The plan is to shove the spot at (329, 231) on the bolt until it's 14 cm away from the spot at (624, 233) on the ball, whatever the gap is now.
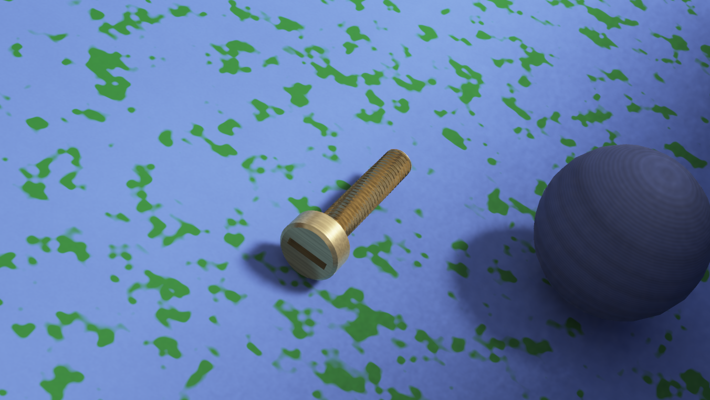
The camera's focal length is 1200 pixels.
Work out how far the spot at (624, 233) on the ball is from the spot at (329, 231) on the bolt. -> 6.7 cm
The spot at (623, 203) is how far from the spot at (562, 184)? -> 1.7 cm
